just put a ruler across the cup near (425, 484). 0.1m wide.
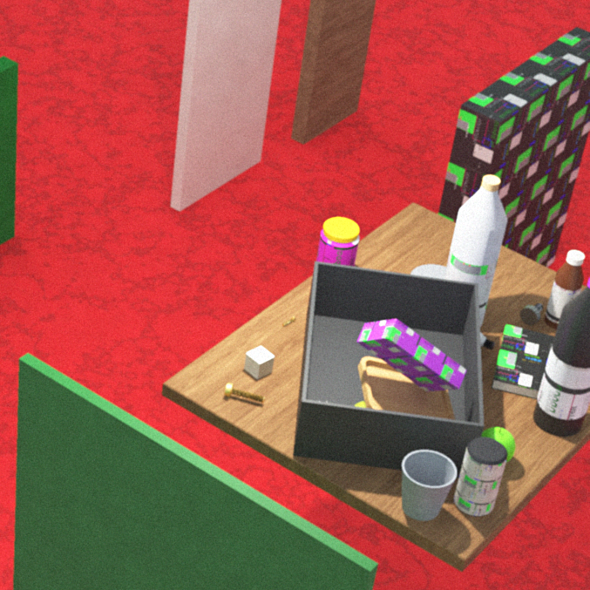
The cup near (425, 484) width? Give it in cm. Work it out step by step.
Real span ≈ 10.0 cm, as given
There's nothing to calculate: the width is 10.0 cm.
